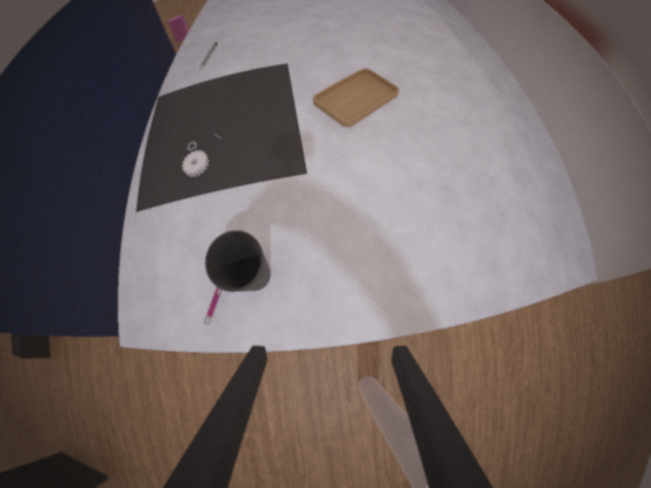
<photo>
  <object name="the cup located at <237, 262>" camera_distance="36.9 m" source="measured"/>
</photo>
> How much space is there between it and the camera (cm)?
36.9 m can't be right. It looks like about 36.9 cm.
